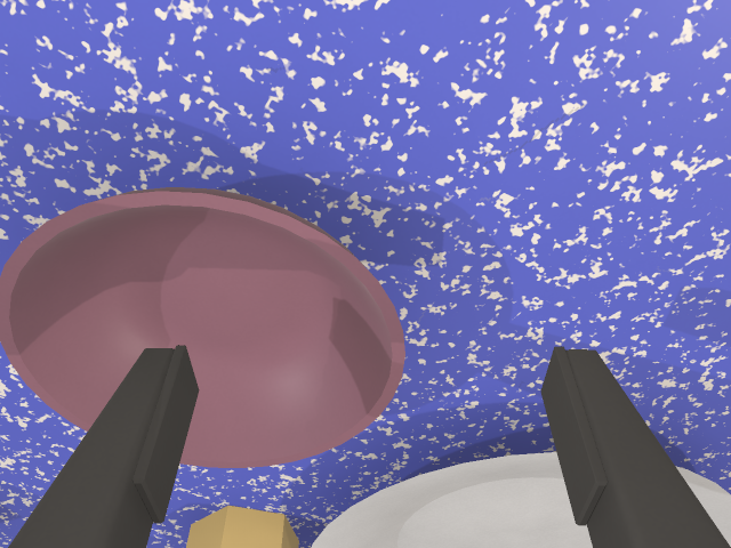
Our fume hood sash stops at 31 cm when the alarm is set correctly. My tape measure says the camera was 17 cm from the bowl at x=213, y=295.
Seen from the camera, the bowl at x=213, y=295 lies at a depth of 17 cm.
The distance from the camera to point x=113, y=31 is 12.7 cm.
